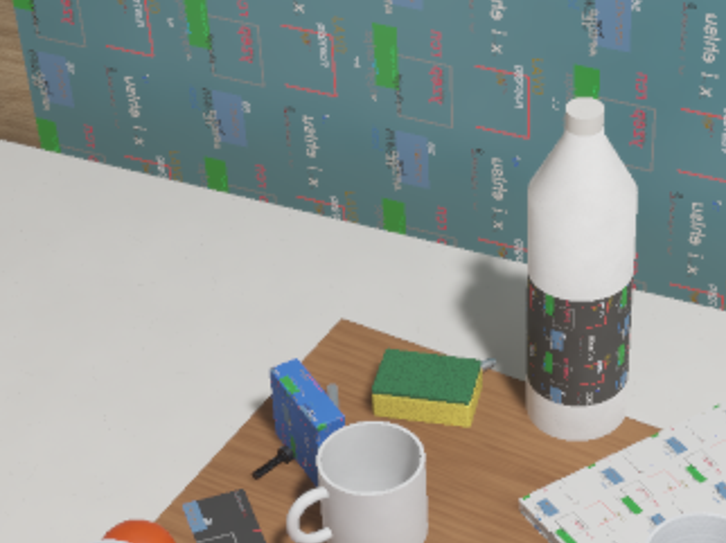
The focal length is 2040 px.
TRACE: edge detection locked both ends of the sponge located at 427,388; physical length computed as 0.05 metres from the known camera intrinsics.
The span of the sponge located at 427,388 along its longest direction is 0.05 metres.
